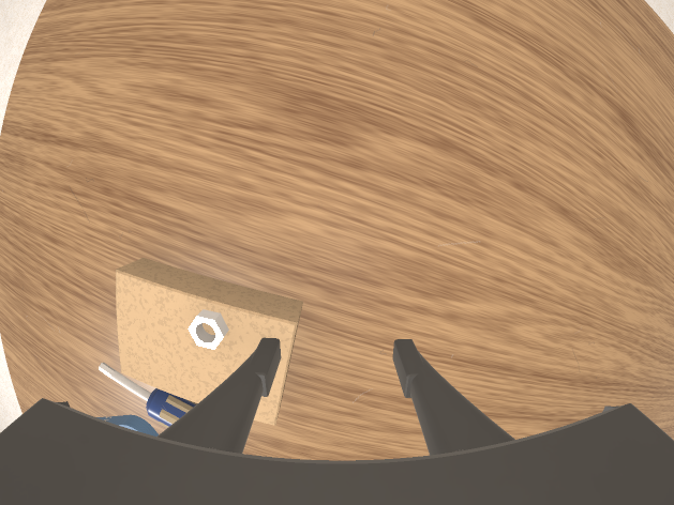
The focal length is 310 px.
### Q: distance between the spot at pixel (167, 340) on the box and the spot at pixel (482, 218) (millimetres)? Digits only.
148

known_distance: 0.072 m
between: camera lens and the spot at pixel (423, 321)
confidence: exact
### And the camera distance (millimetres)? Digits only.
72

